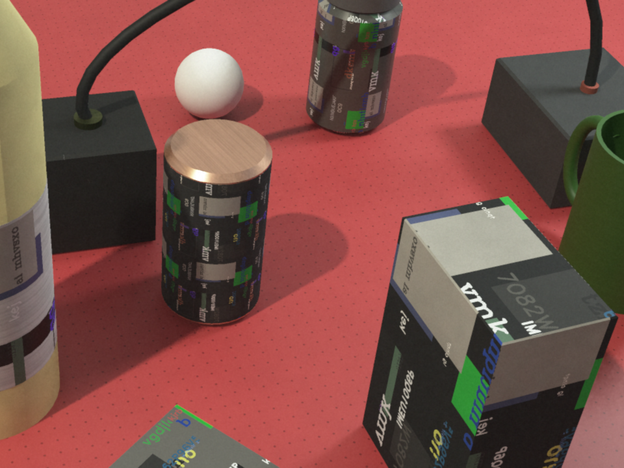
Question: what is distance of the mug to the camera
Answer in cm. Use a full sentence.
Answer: Relative to the camera, the mug sits at a depth of 71.1 cm.

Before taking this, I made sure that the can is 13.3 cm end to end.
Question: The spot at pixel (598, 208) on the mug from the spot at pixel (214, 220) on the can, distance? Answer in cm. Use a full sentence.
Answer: The 3D distance between the spot at pixel (598, 208) on the mug and the spot at pixel (214, 220) on the can comes to 25.6 cm.

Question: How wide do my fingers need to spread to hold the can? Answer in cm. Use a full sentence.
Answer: For the can, the width is 6.4 cm.

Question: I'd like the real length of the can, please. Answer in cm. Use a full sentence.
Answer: The overall length of the can works out to 13.3 cm.

